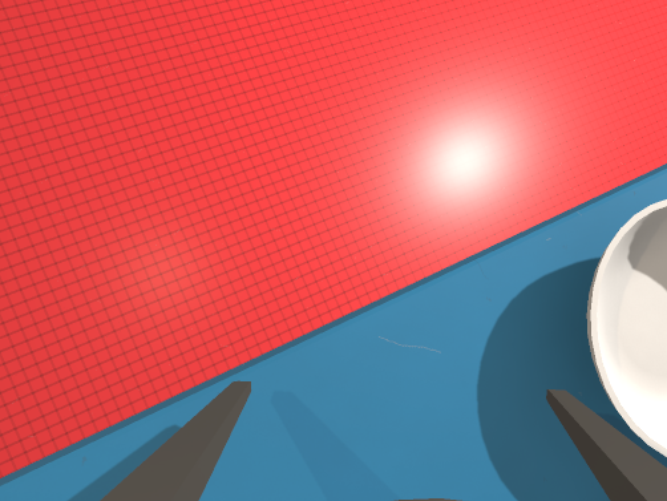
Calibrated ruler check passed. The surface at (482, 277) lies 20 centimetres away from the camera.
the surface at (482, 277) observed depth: 20 centimetres.
